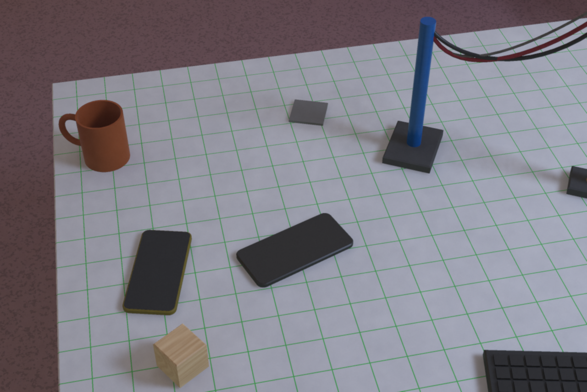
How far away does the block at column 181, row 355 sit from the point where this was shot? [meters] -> 1.039
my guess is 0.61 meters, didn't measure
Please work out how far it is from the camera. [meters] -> 1.039
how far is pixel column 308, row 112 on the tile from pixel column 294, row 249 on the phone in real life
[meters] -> 0.309
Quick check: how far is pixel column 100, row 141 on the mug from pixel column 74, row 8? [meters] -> 1.651
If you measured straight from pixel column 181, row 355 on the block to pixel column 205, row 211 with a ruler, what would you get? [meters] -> 0.291
